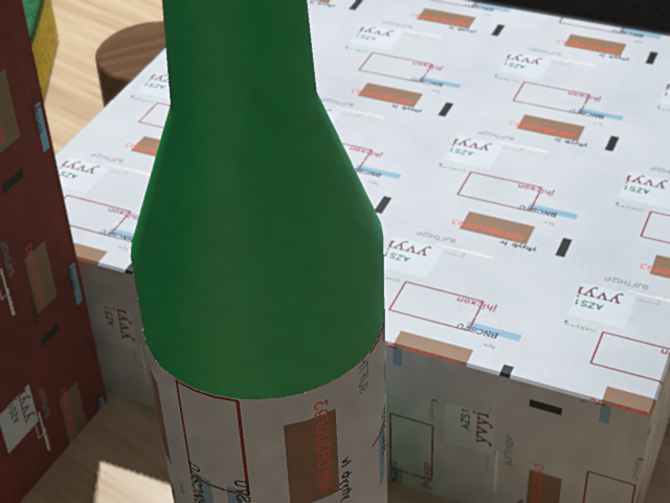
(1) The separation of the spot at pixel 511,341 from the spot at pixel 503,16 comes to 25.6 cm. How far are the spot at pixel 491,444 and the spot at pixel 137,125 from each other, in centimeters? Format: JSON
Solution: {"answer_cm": 23.9}
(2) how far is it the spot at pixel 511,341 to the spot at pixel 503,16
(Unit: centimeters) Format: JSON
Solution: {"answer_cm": 25.6}
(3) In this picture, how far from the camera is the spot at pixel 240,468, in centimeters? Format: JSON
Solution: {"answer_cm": 40}
